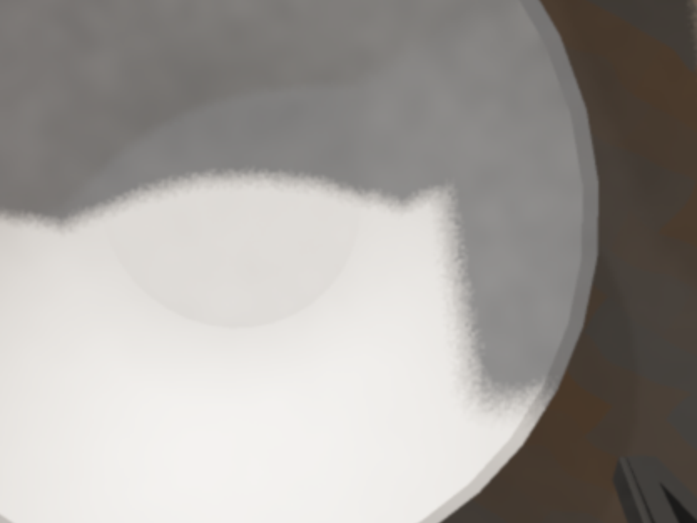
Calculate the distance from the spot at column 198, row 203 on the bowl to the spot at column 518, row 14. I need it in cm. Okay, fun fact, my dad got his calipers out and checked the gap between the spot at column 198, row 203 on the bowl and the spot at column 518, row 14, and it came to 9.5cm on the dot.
9.5
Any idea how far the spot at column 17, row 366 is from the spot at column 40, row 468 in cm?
2.6
